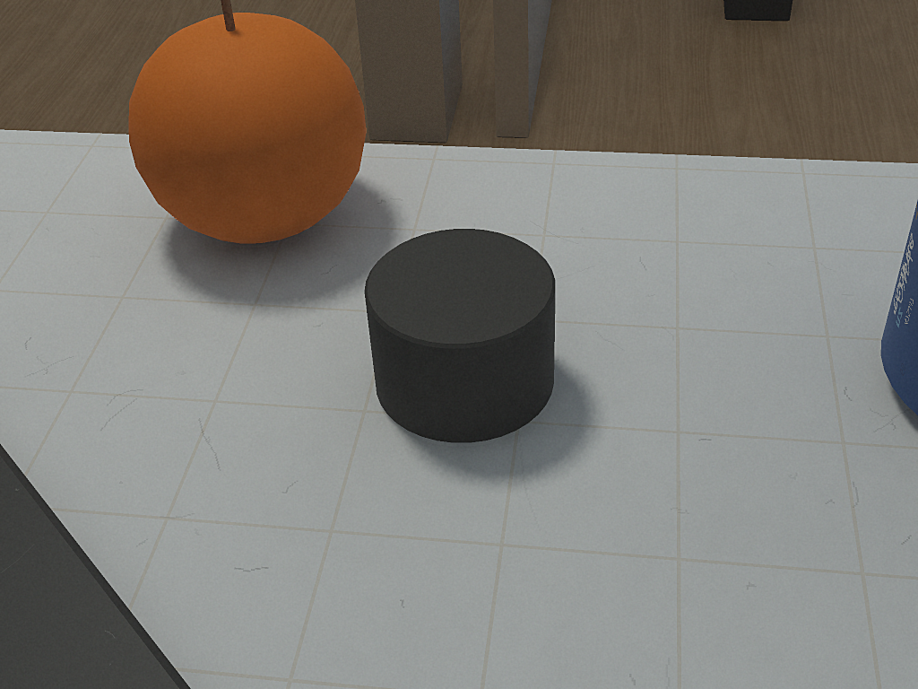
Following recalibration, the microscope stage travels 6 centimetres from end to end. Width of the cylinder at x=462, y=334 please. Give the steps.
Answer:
Distance ≈ 27.8 cm
Opposite edges: (369, 335), (554, 335)
Size in the image = 554 − 369 = 185 px
Focal length ≈ 1180 px
Actual size = distance × size in the image ÷ focal length = 27.8 × 185 ÷ 1180 = 4.4 cm
